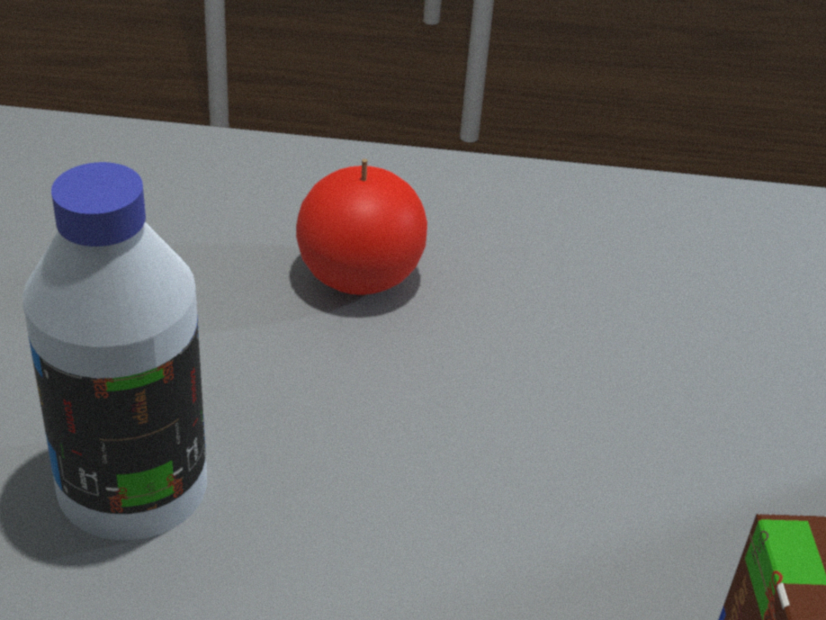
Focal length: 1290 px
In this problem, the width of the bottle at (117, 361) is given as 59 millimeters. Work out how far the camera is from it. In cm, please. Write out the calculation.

True size = 5.9 cm (from the question)
Edges: (34, 364), (198, 337)
Size in pixels = sqrt((198 - 34)^2 + (364 - 337)^2) = 166 px
Depth = focal length * true size / size in pixels = 1290 * 5.9 / 166 = 45.8 cm
